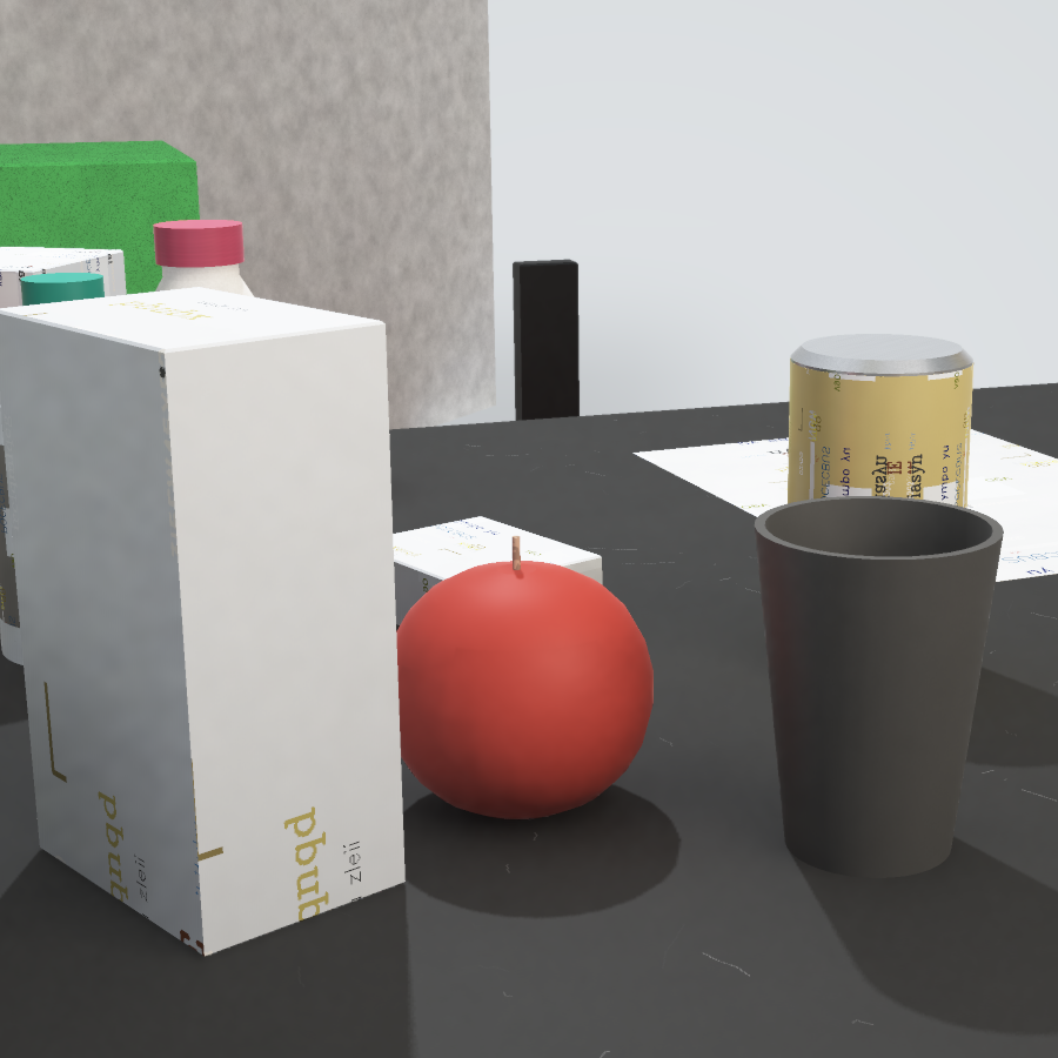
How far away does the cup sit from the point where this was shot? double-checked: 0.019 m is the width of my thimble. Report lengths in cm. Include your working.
Physical span ≈ 5.8 cm
Edge pixels: (770, 687), (977, 687)
Span in pixels = 977 - 770 = 207 px
Focal length ≈ 1900 px
Distance = focal length · physical span / span in pixels = 1900 · 5.8 / 207 = 53.2 cm
